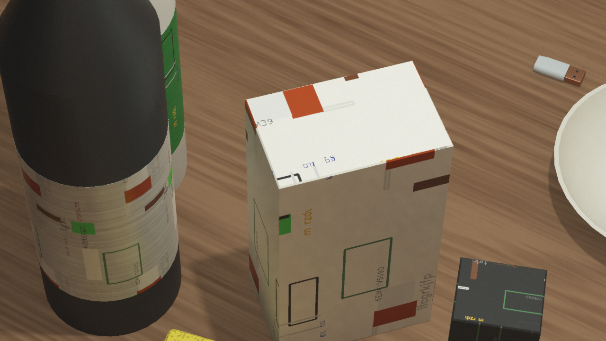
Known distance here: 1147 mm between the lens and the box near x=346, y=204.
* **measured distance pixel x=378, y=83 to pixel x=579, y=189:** 279 mm
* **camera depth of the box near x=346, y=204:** 1147 mm
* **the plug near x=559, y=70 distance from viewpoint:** 1458 mm
